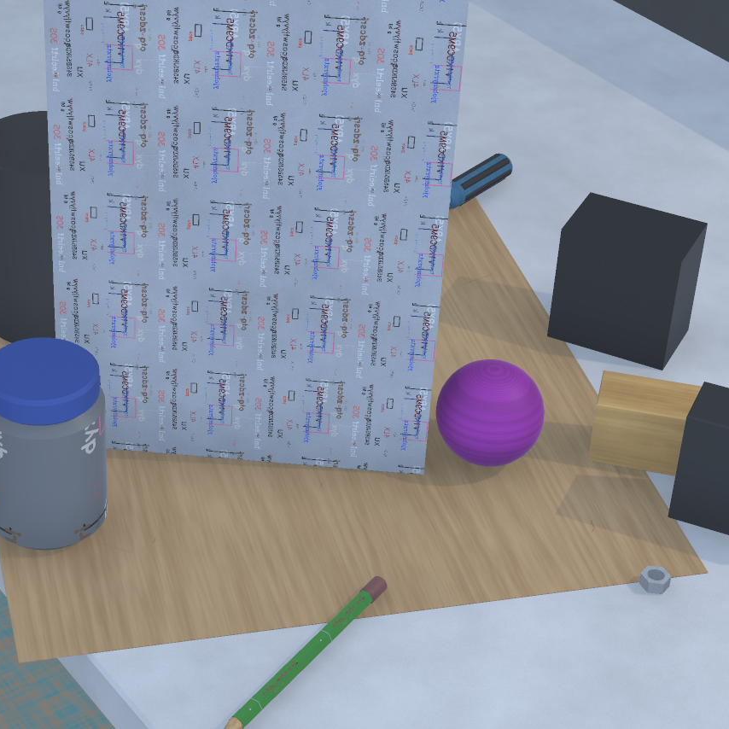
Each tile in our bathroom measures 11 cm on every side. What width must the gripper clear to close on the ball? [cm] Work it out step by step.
Depth: about 104.8 cm
Edges: (451, 374), (527, 450)
Size in the image = sqrt((527 - 451)^2 + (450 - 374)^2) = 107 px
Focal length: about 2010 px
Real size = depth * size in the image / focal length = 104.8 * 107 / 2010 = 5.6 cm
